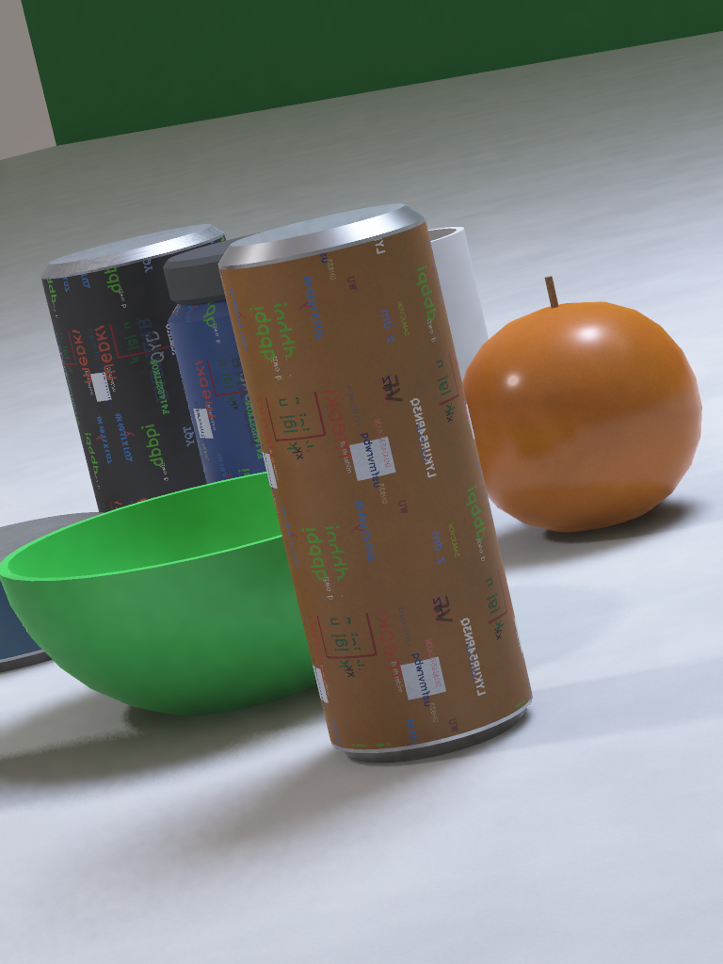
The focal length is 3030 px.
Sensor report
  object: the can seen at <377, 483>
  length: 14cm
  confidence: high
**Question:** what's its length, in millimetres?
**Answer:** 140 millimeters

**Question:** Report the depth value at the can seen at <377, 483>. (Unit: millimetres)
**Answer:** 754 millimeters

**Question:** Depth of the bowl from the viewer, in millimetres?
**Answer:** 832 millimeters

